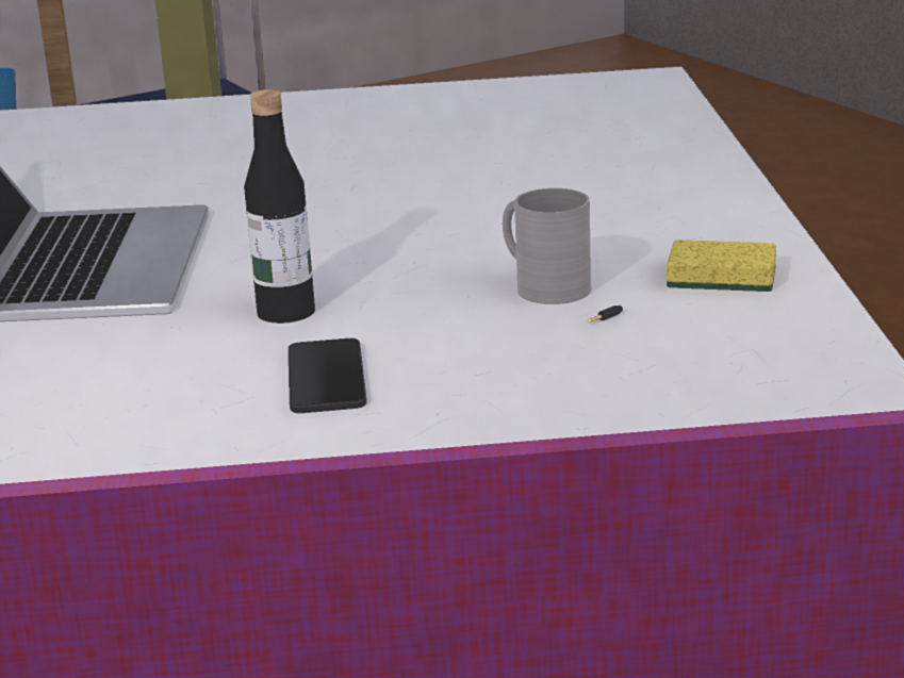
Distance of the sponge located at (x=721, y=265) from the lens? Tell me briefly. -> Maybe 1.79 metres.
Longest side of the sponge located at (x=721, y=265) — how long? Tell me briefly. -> Maybe 0.11 metres.
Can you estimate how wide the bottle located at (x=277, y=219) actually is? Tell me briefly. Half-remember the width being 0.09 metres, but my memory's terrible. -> Close to 0.06 metres.
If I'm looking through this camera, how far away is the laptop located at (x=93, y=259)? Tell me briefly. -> About 1.91 metres from the camera.
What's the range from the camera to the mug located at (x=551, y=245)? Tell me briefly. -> Depth: 1.75 metres.
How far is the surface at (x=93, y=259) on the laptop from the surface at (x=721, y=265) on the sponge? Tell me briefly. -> Roughly 0.69 metres.
